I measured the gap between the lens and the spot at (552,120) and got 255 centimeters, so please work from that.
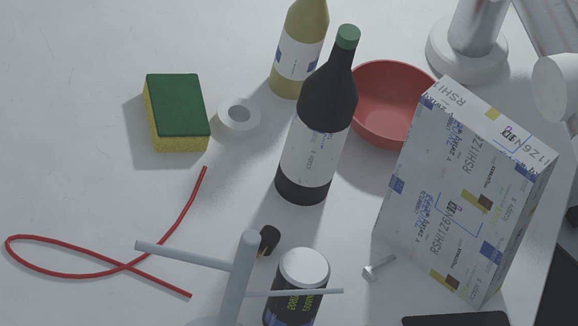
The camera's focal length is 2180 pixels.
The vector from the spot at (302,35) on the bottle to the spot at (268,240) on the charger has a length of 27 centimeters.
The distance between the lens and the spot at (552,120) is 255 centimeters.
